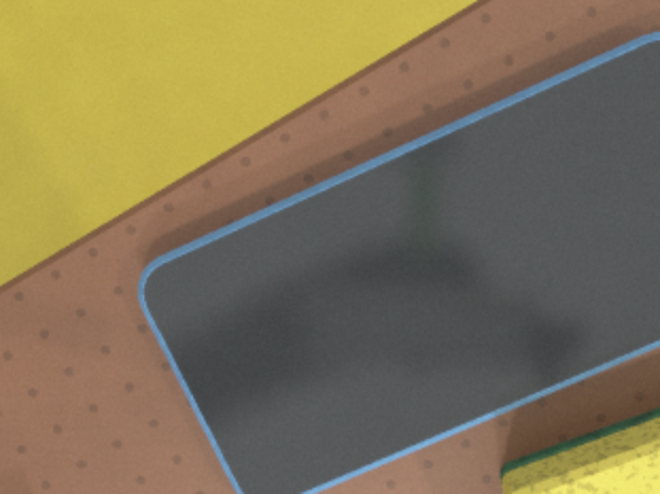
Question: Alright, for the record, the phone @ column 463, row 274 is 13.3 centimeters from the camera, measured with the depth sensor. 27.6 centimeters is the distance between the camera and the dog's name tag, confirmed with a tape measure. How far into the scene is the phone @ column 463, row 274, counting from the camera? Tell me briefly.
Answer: The z-distance from the camera to the phone @ column 463, row 274 is 13.3 centimeters.

